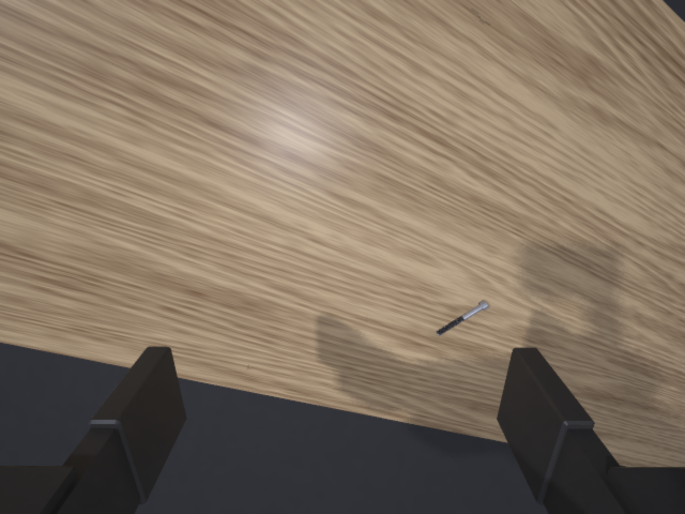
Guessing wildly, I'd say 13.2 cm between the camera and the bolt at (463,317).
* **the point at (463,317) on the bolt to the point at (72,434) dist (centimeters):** 18.3
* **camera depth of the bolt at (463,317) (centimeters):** 17.5
